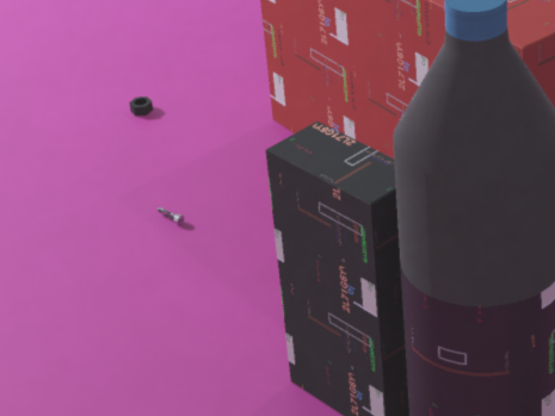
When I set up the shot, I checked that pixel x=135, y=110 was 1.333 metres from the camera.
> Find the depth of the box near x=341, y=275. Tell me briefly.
0.966 metres.
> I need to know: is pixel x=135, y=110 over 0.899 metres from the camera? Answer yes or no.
yes
